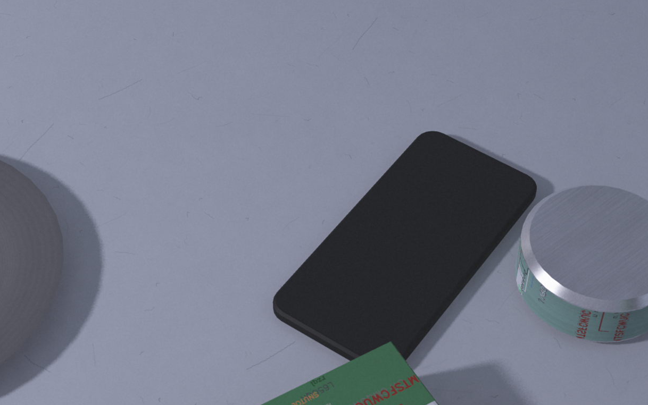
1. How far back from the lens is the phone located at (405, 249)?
Roughly 76.5cm.
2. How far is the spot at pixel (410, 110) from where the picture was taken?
Roughly 84.5cm.
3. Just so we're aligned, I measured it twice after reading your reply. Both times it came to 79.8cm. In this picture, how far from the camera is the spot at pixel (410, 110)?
79.8cm.
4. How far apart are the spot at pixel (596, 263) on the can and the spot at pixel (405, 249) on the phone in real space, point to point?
Roughly 9.8cm.
